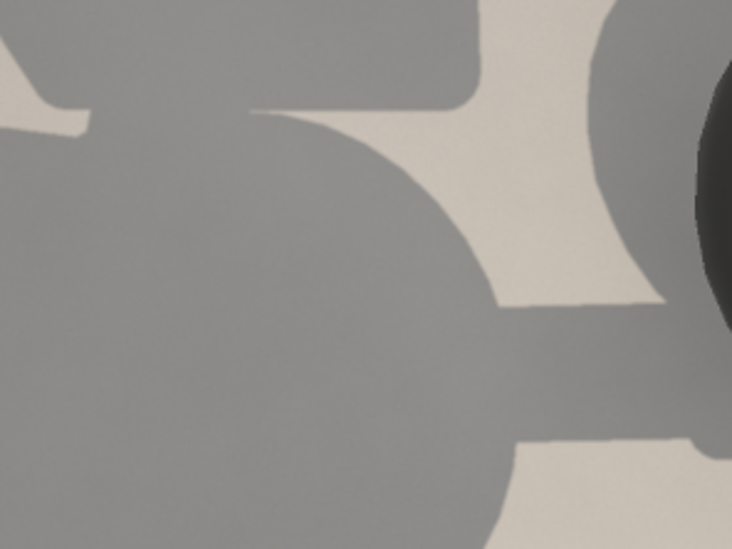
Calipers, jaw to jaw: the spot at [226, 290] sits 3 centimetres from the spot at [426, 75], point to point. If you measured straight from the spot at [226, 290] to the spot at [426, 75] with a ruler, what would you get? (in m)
0.03 meters.

